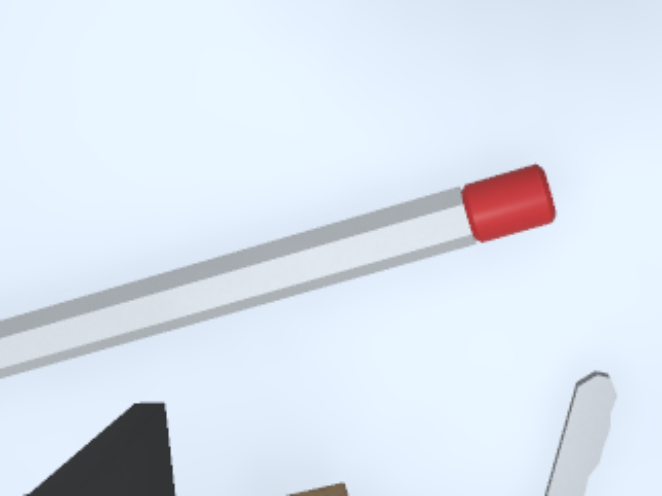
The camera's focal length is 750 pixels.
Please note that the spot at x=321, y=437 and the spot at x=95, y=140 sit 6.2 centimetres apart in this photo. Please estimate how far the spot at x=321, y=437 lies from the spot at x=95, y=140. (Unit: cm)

6.2 centimetres.

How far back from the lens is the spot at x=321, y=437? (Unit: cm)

Roughly 13.2 centimetres.

